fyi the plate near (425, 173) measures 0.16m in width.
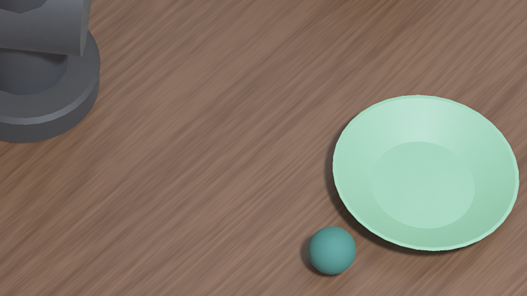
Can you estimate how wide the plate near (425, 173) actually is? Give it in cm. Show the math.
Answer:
Real size ~ 16.0 cm (from the question)
Answer: 16.0 cm
